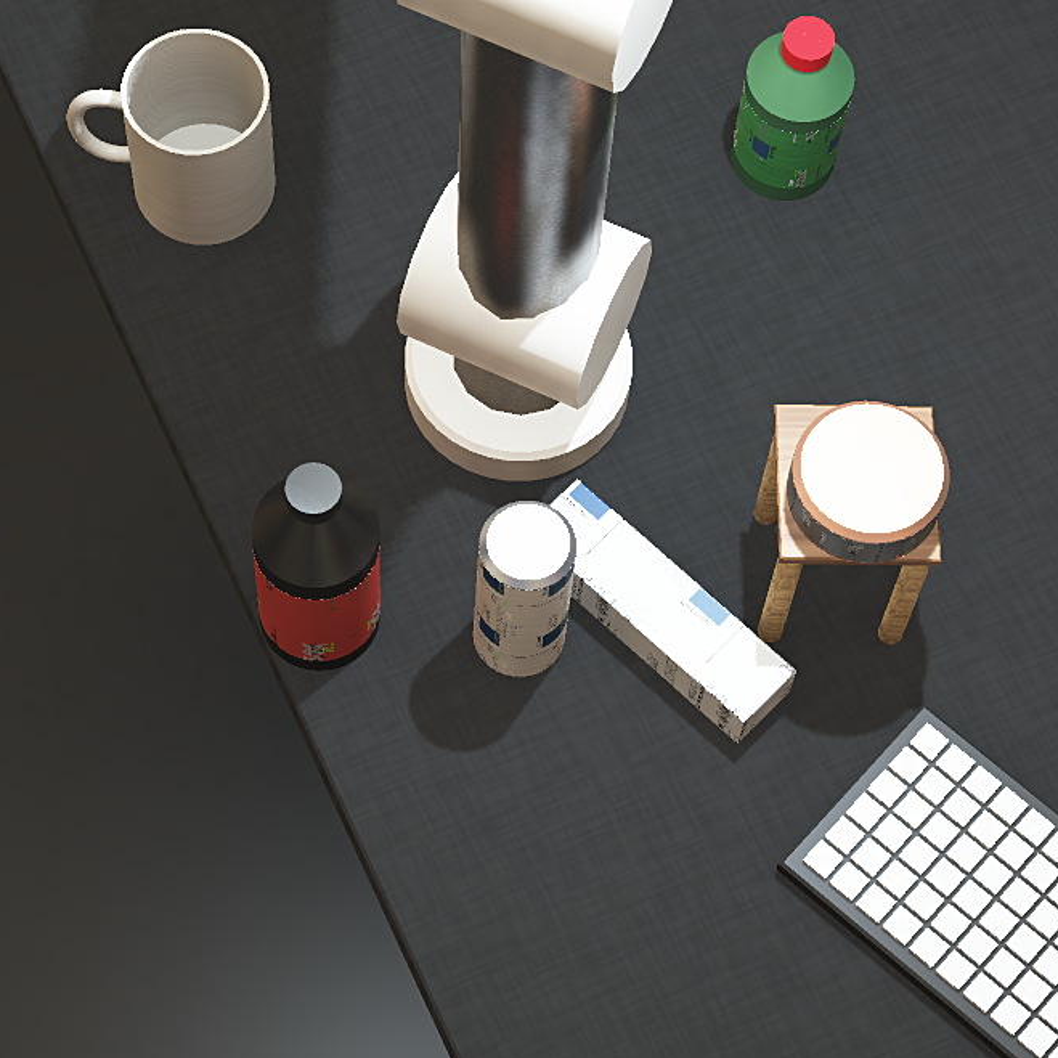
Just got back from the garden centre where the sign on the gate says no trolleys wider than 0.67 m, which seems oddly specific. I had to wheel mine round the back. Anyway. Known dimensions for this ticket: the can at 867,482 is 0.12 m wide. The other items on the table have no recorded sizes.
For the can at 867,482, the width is 0.12 m.
